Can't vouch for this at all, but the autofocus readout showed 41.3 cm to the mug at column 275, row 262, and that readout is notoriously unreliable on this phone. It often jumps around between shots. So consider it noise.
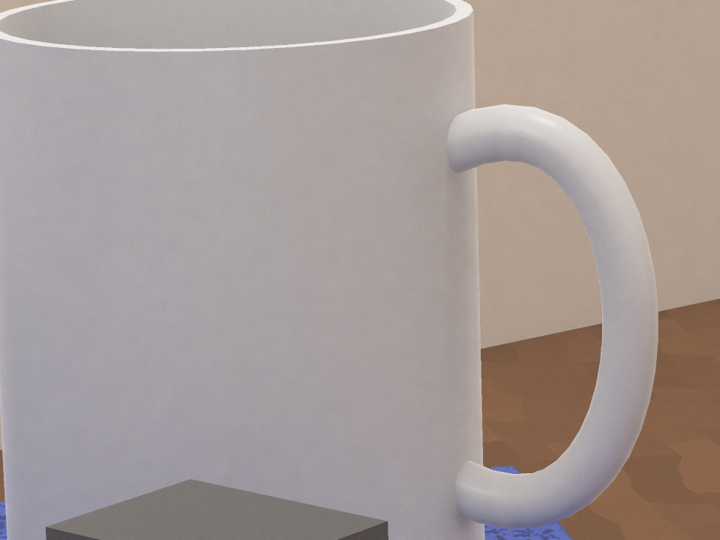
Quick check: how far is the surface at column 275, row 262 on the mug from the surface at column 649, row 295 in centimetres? about 6.6 cm
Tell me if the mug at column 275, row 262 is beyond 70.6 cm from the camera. no
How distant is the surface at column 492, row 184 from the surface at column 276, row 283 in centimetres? about 314.8 cm
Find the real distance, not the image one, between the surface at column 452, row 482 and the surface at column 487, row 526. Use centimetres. about 8 cm
